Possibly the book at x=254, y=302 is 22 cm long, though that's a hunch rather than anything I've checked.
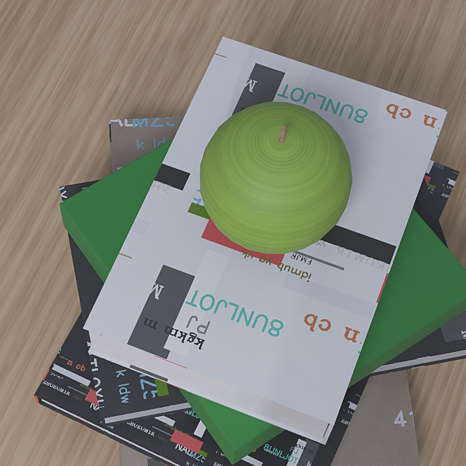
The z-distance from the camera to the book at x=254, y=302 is 52.8 cm.
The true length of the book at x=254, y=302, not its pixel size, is 18.6 cm.
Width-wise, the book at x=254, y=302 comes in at 12.6 cm.
